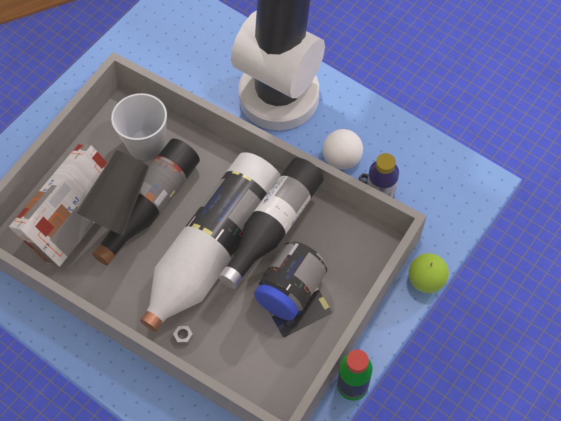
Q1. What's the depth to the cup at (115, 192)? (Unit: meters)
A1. 1.39 m

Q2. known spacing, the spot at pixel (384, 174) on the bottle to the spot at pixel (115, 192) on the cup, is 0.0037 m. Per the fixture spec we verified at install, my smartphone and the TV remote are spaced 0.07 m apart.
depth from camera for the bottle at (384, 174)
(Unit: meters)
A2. 1.45 m

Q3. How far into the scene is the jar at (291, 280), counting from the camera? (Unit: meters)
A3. 1.38 m

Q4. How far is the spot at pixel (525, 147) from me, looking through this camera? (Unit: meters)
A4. 2.31 m

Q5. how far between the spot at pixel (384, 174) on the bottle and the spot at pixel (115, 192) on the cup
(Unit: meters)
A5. 0.0037 m can't be right. It looks like about 0.41 m.

